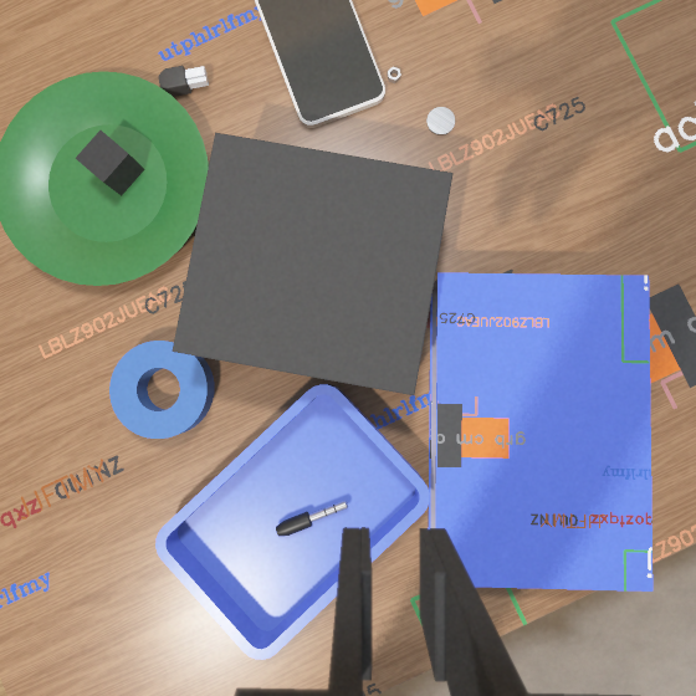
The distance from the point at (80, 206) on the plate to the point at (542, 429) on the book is 383 millimeters.
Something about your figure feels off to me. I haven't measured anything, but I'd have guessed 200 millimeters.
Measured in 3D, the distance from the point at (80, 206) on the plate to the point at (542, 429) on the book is 383 millimeters.
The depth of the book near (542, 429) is 343 millimeters.
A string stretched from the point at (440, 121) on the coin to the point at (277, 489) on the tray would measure 309 millimeters.
